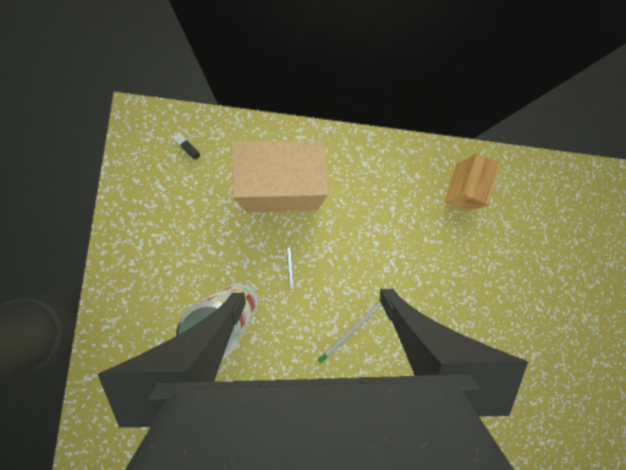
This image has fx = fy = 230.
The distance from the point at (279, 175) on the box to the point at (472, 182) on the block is 27.9 cm.
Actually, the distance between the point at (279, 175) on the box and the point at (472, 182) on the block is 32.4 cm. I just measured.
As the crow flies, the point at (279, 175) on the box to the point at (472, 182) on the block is 32.4 cm.
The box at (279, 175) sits 29.6 cm from the camera.
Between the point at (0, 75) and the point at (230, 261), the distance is 197.9 cm.
